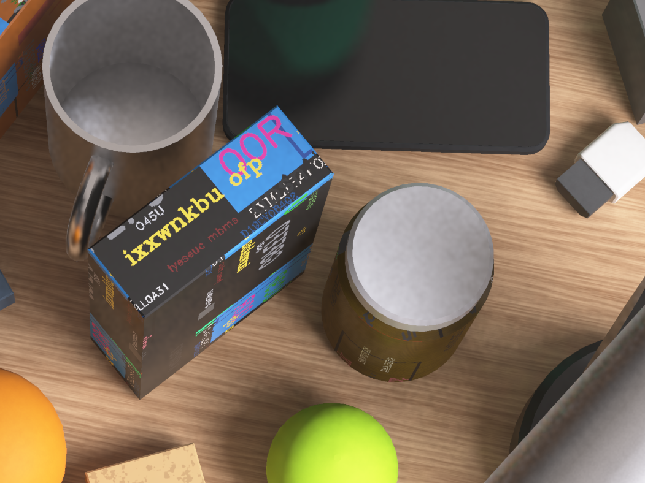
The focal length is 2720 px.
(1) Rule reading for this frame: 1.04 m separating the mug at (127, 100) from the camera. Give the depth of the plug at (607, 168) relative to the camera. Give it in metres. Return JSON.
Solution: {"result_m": 1.037}
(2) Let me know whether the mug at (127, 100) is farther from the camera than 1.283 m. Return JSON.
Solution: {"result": false}
